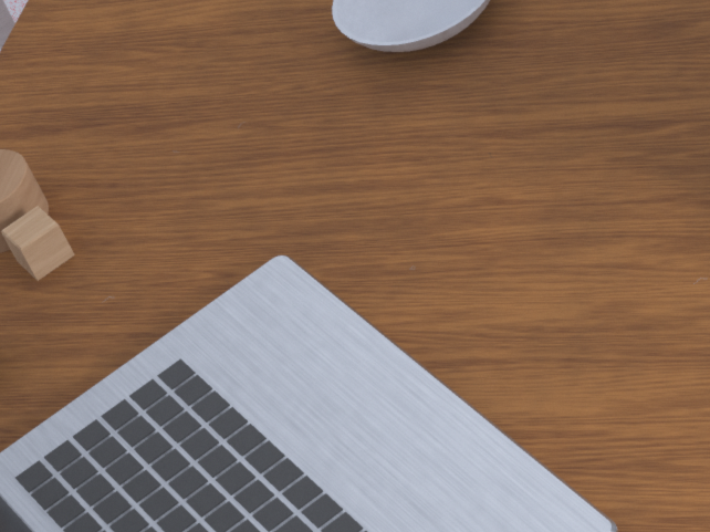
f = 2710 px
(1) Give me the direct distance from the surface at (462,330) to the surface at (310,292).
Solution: ~0.1 meters
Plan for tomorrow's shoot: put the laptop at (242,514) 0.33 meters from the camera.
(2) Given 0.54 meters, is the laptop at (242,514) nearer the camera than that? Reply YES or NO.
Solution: NO
